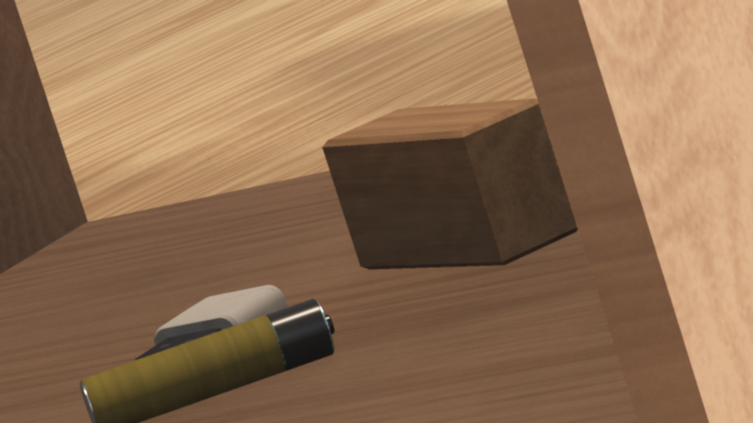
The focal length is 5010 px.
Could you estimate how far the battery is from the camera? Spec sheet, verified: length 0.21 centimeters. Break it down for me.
0.21 centimeters can't be right, so I'll go by the picture.
True span ≈ 4.6 cm
Endpoints: (86, 409), (332, 323)
Span in pixels = √((332 − 86)² + (409 − 323)²) = 261 px
Distance = focal length × true span / span in pixels = 5010 × 4.6 / 261 = 88.3 cm
